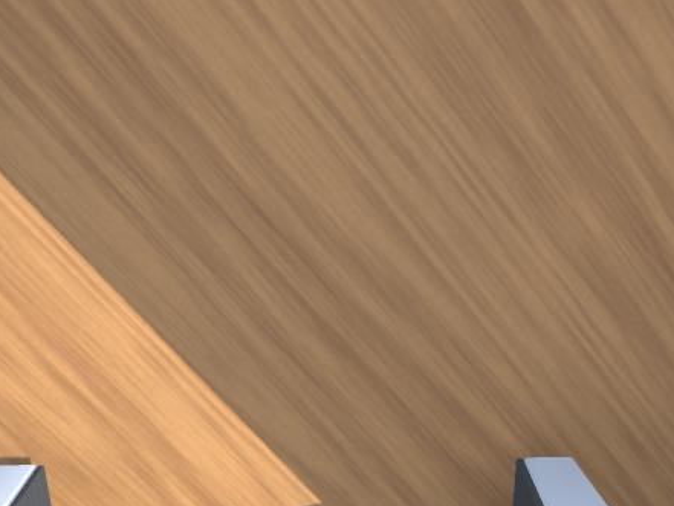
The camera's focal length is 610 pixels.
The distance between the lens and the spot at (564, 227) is 7.8 centimeters.
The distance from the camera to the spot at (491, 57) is 7 centimeters.
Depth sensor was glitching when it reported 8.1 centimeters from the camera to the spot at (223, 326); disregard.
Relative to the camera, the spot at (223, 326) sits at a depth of 8.4 centimeters.
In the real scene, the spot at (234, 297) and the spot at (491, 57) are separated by 4.4 centimeters, point to point.
